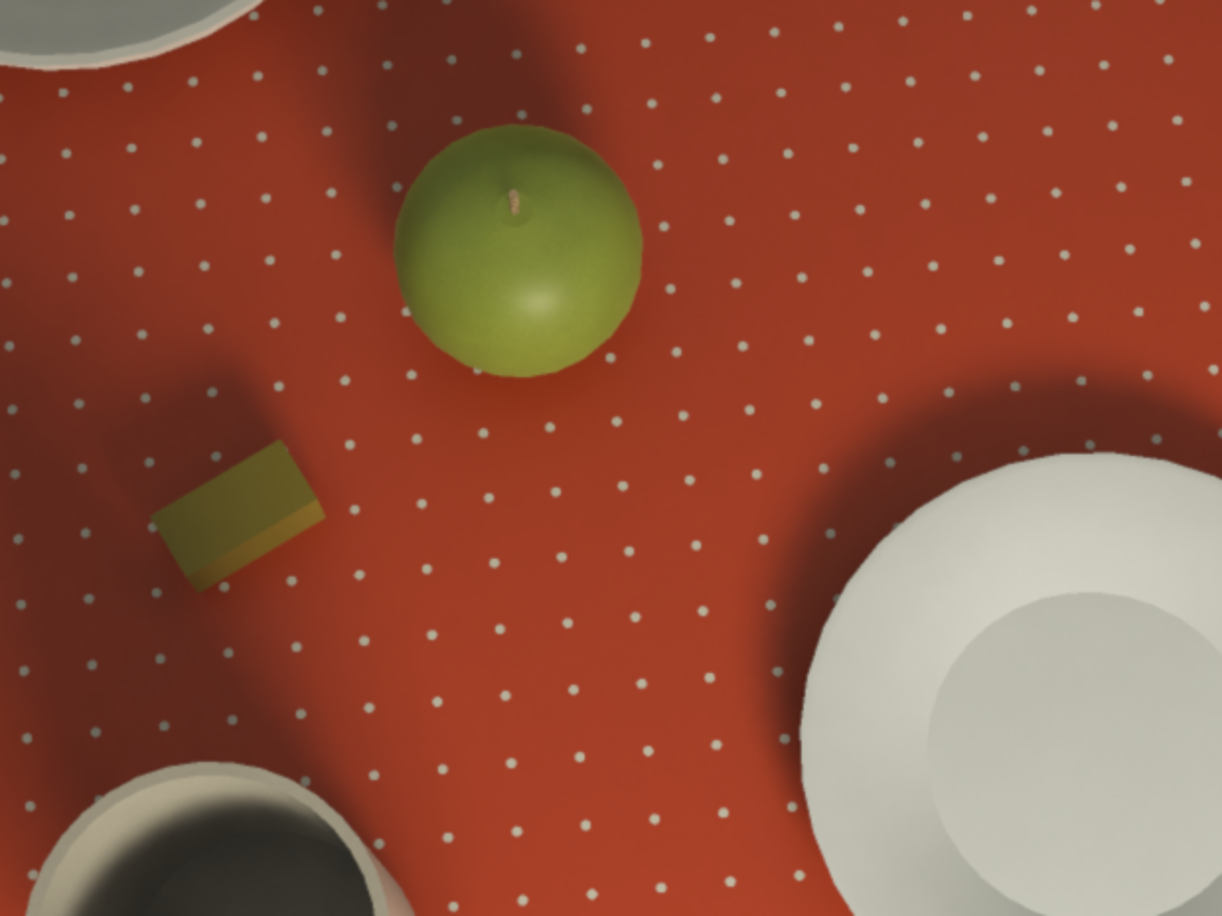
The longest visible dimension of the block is 4 cm.
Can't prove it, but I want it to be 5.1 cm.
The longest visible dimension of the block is 4 cm.
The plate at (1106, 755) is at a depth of 64.4 cm.
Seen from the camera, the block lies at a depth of 64.1 cm.
